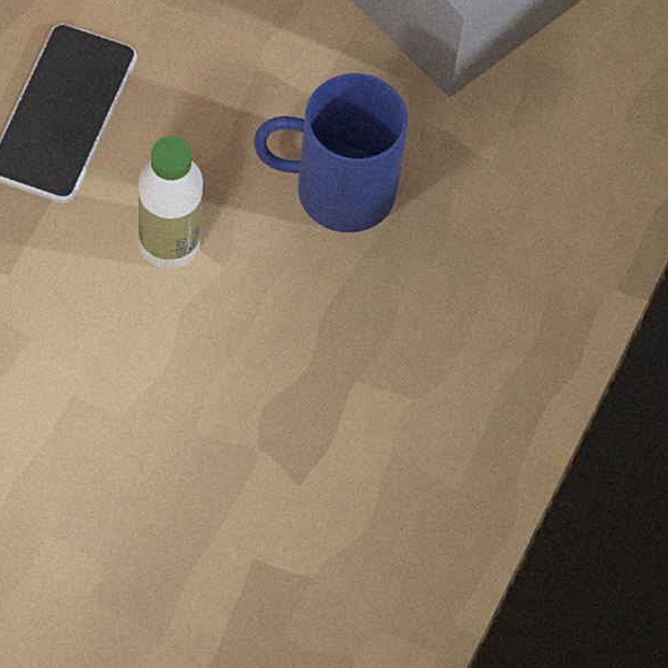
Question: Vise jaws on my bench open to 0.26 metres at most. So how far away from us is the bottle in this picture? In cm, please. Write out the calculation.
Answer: Physical size: about 4.6 cm
Edge pixels: (139, 202), (201, 202)
Size in the image = 201 - 139 = 62 px
Focal length: about 3130 px
Depth = focal length * physical size / size in the image = 3130 * 4.6 / 62 = 232.2 cm
